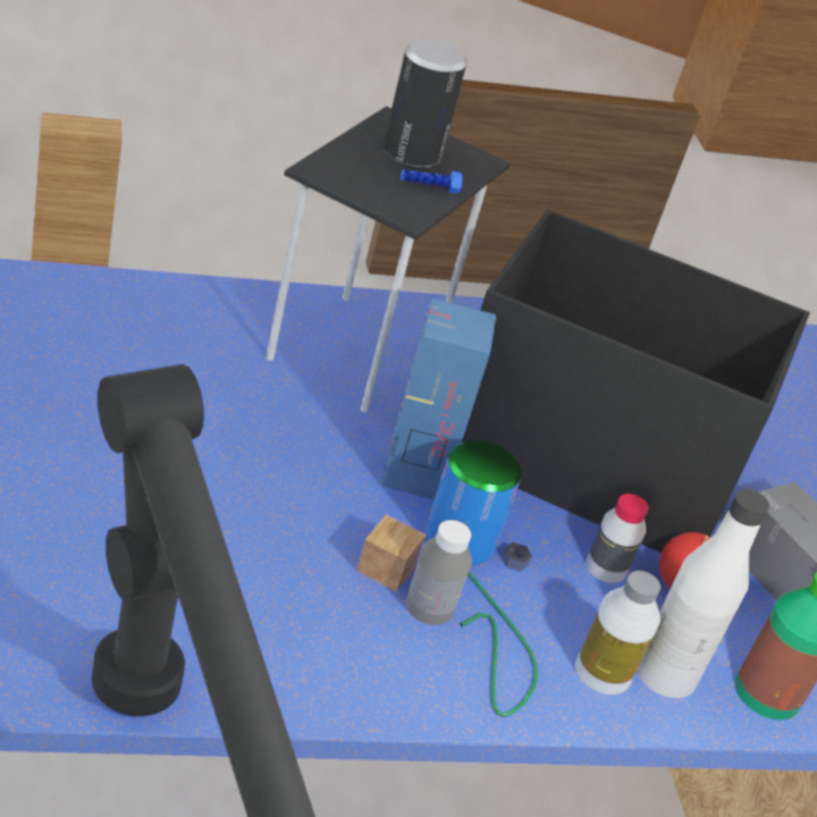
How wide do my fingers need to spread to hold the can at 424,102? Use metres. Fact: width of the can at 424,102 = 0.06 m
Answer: 0.06
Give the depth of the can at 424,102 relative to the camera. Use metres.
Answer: 1.45
